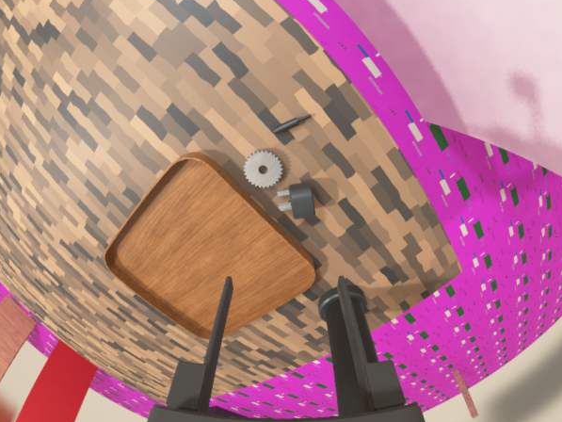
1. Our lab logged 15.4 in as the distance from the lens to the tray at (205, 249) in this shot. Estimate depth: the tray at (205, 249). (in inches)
15.4 in
